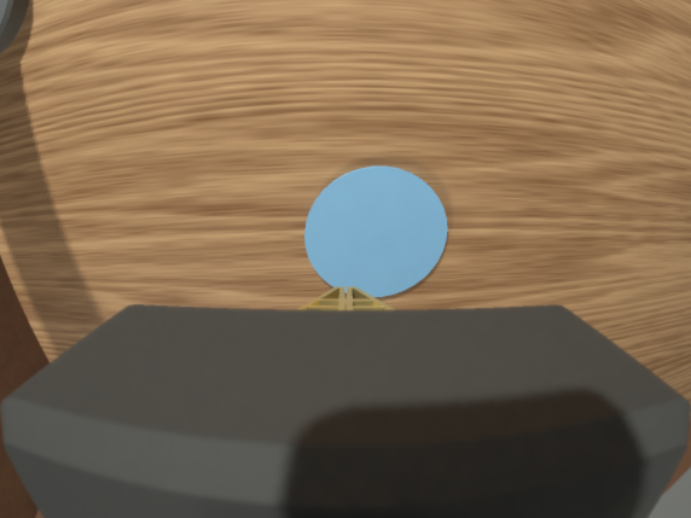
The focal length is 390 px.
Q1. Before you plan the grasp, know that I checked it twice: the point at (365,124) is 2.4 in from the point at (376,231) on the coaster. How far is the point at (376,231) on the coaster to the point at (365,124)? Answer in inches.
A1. 2.4 in

